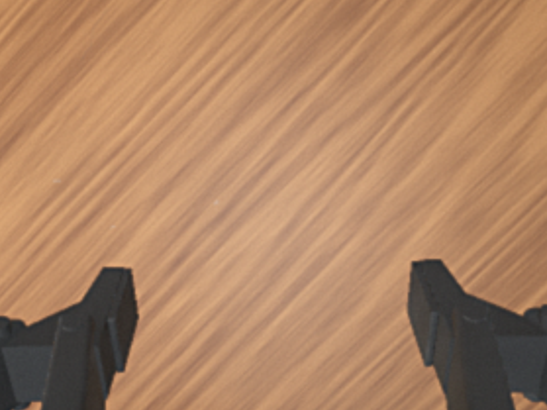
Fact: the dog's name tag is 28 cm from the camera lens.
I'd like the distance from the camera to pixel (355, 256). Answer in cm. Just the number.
21.8
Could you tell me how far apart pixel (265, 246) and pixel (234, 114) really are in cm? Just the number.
4.8
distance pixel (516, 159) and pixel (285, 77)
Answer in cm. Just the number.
8.4
